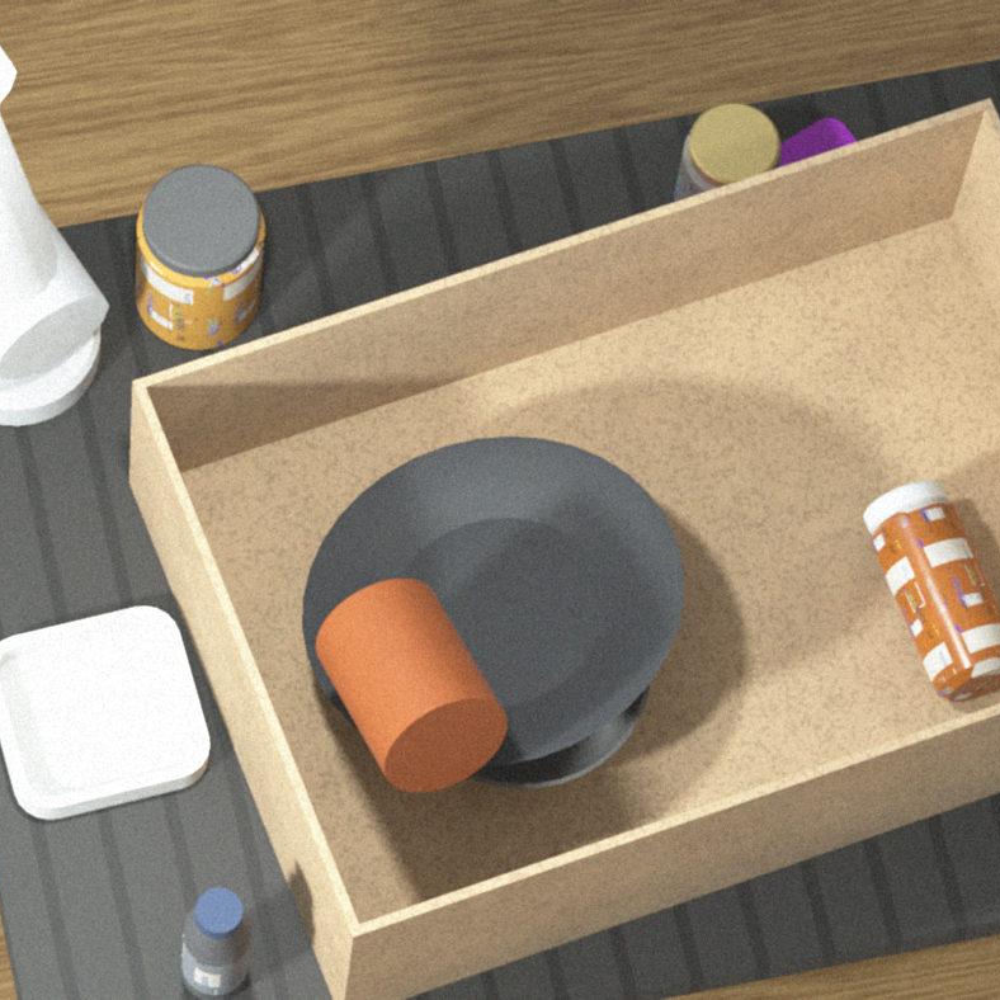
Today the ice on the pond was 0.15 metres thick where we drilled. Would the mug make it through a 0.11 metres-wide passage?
Yes.
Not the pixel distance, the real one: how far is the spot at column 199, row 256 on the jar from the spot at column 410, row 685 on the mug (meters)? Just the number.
0.37
